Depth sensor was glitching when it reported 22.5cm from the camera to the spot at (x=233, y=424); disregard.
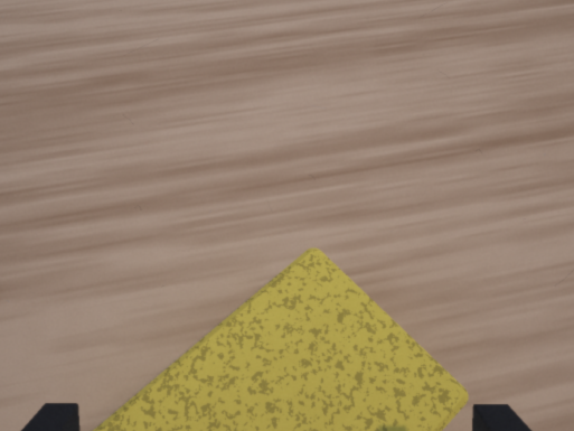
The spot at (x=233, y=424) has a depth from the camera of 18.8cm.
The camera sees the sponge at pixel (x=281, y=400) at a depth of 19.3cm.
